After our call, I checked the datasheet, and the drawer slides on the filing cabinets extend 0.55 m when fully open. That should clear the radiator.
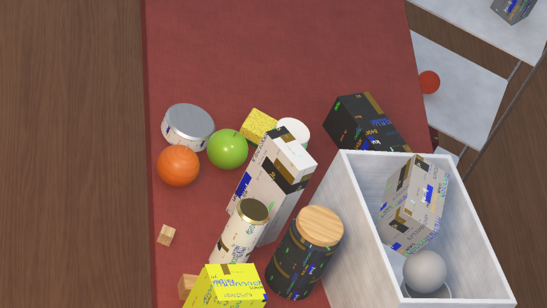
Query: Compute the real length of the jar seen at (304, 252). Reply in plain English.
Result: Maybe 0.16 m.
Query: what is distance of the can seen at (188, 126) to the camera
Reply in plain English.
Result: About 2.77 m.
